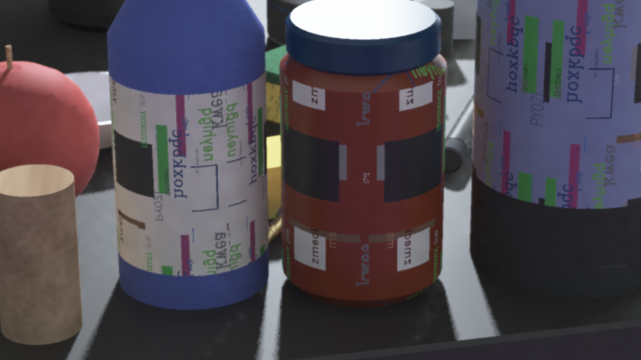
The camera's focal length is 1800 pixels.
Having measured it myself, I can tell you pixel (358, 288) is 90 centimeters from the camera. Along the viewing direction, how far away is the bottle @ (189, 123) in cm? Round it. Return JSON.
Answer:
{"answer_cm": 87}
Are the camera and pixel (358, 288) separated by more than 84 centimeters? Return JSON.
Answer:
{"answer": true}
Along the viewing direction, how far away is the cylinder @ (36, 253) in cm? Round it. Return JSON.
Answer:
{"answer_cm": 86}
